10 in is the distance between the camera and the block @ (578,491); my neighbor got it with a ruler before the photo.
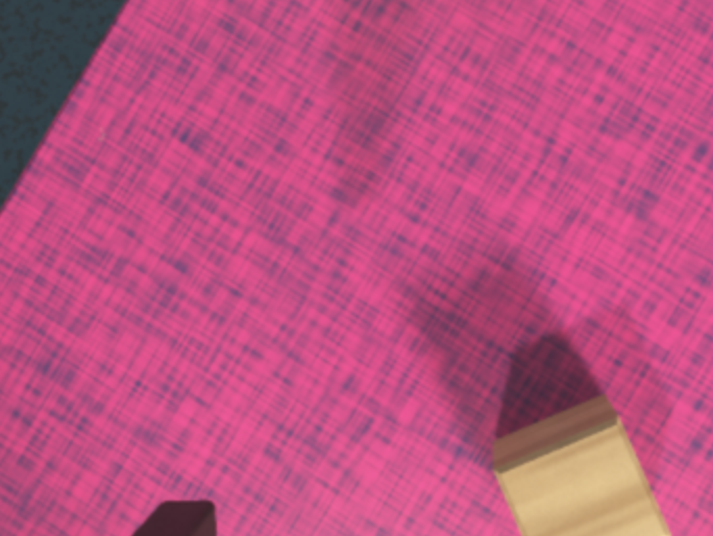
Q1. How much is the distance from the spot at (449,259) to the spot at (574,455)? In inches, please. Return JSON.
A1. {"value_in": 3}

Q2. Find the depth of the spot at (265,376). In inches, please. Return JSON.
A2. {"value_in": 12}

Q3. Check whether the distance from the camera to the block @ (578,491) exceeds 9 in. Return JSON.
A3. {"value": true}

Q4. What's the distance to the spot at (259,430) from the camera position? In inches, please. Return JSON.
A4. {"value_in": 12}

